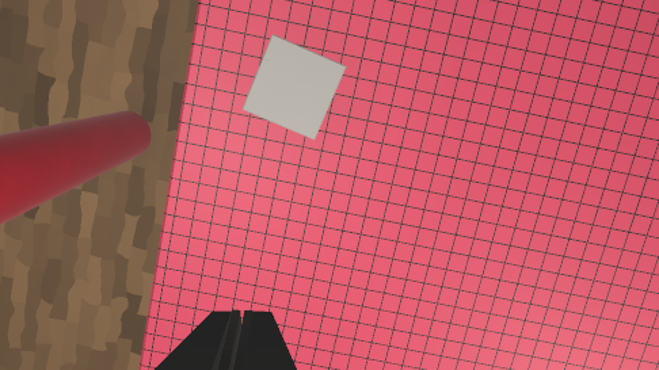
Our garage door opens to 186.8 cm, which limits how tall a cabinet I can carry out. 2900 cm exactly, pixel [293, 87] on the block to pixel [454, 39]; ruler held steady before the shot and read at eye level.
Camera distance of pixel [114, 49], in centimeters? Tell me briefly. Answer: Approximately 102.3 cm.
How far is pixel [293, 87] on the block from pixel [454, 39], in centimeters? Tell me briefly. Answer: That 2900 cm doesn't fit this picture. I'd estimate 11.8 cm.
